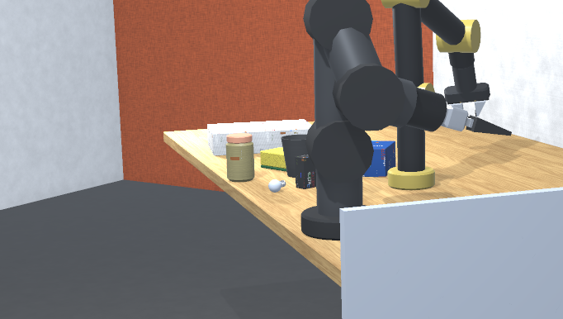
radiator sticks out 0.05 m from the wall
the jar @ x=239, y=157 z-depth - 2.27 m
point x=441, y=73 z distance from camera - 3.24 m
